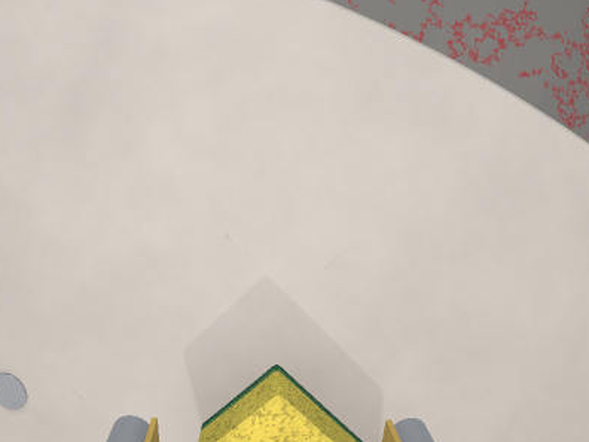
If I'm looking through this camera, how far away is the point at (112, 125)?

About 21.8 cm

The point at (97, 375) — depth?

About 24.1 cm

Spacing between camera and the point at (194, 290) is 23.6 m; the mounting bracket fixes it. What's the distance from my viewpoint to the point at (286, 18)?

About 21.5 cm

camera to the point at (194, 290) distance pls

That 23.6 m doesn't fit this picture. I'd estimate 23.6 cm.

